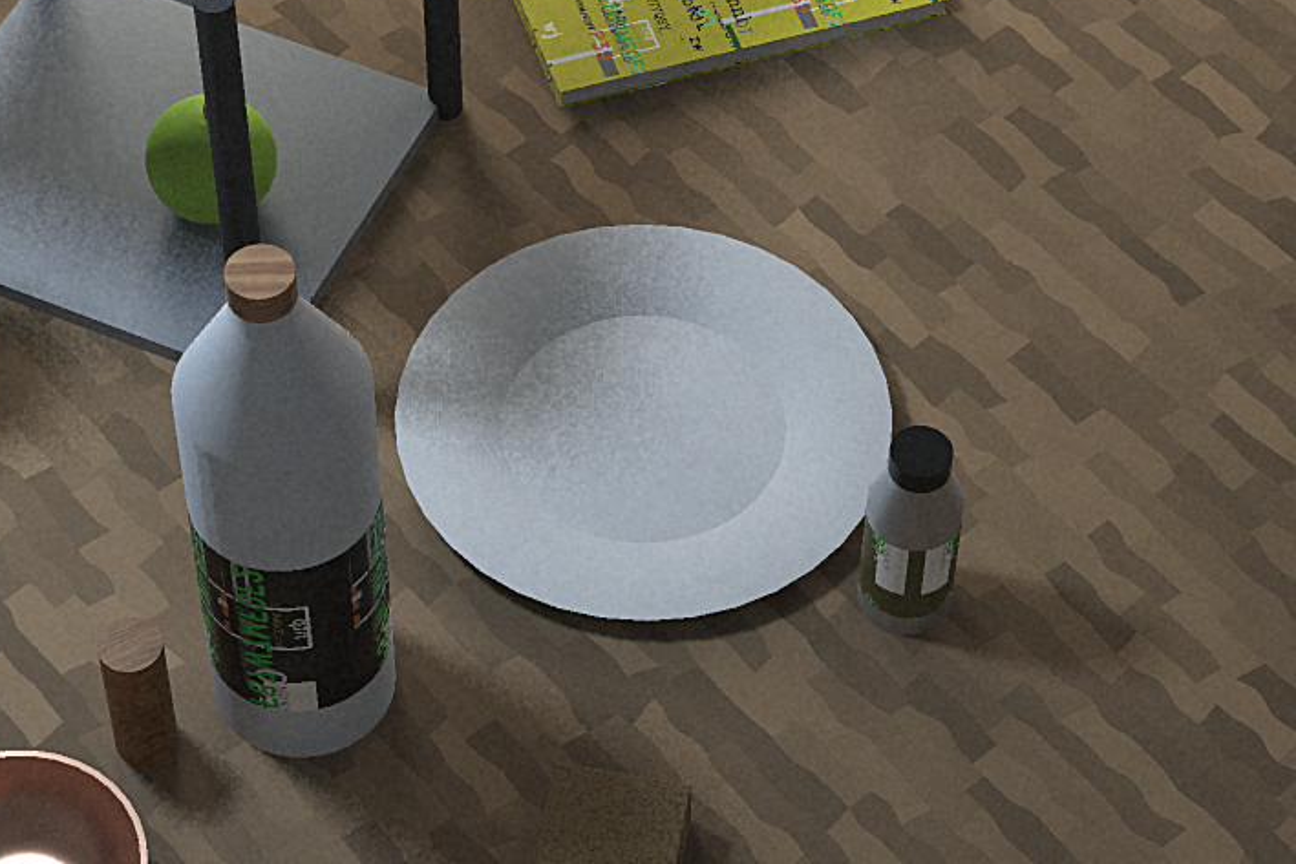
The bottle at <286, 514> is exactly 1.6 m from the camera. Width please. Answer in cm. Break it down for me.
Depth ≈ 160.0 cm (from the question)
Opposite edges: (189, 508), (381, 493)
Span in the image = √((381 - 189)² + (508 - 493)²) = 193 px
Focal length ≈ 3650 px
Real span = depth · span in the image / focal length = 160.0 · 193 / 3650 = 8.5 cm
